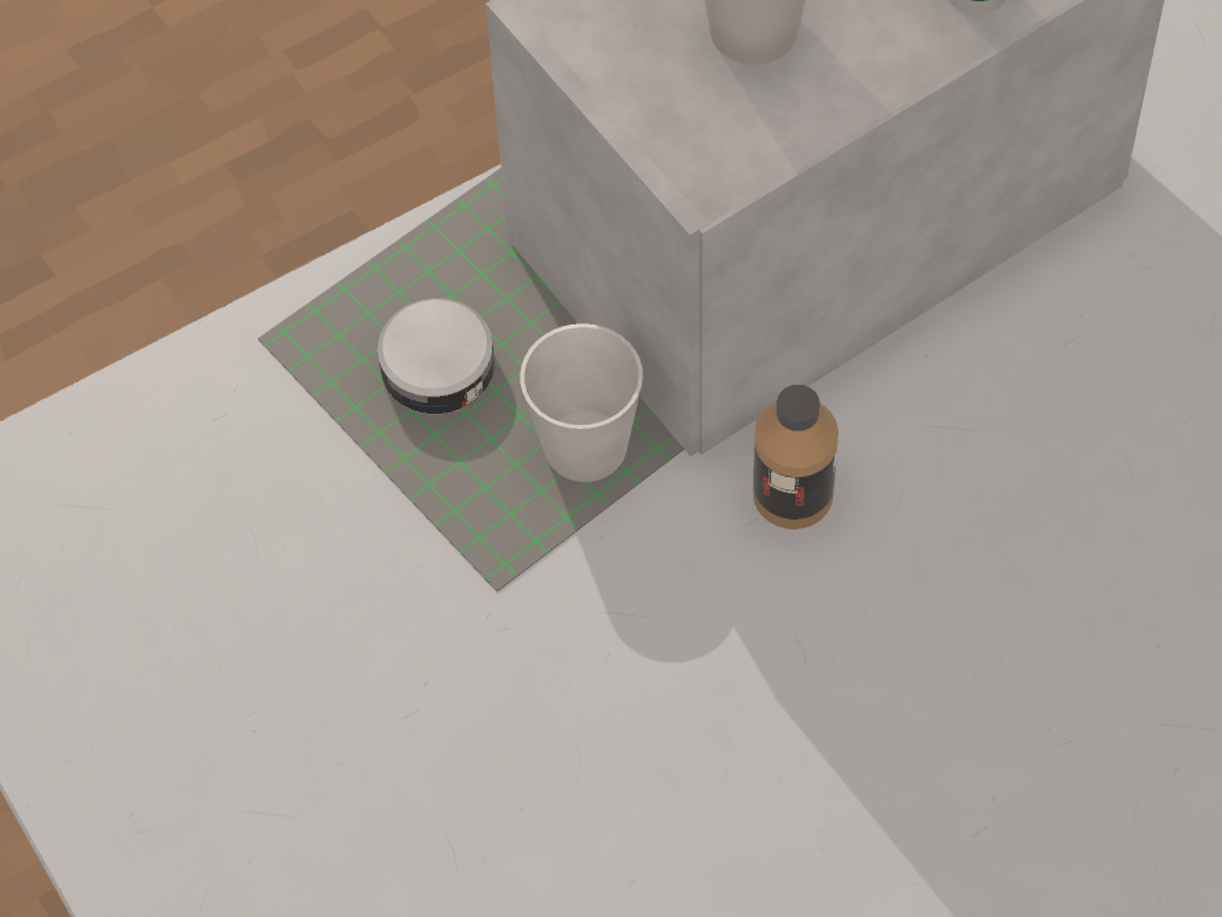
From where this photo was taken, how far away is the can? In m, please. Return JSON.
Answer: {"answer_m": 2.25}
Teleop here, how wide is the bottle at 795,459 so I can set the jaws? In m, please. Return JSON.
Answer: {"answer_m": 0.06}
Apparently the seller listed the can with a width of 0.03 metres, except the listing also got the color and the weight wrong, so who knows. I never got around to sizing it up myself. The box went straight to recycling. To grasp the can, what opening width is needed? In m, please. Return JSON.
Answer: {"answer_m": 0.08}
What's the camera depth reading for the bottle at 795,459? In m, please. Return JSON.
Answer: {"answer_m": 2.13}
